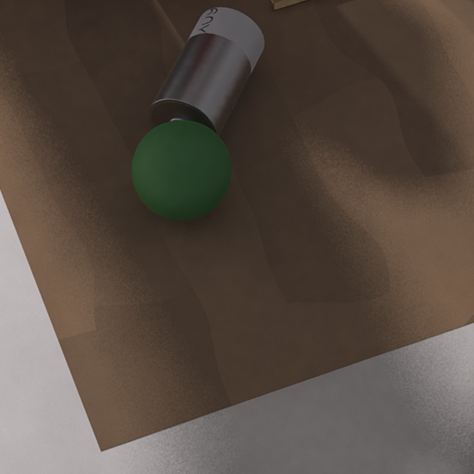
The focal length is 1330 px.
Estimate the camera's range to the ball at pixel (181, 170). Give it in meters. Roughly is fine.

0.54

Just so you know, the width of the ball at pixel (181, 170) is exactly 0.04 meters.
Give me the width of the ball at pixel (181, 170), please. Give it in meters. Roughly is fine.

0.04

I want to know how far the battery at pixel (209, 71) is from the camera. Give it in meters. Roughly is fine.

0.56

